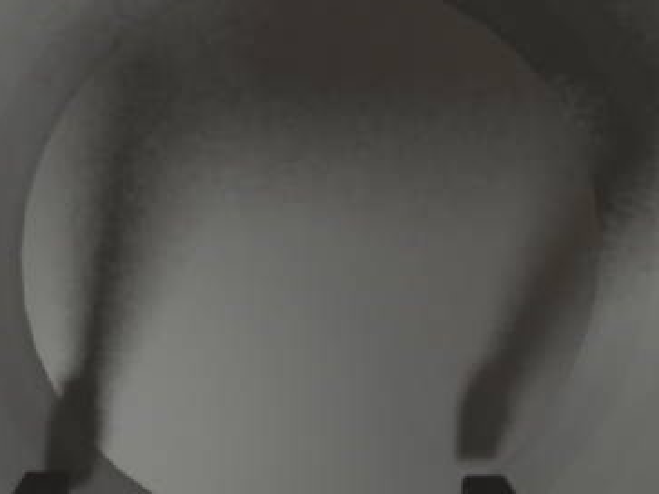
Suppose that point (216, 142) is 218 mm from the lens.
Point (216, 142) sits 218 mm from the camera.
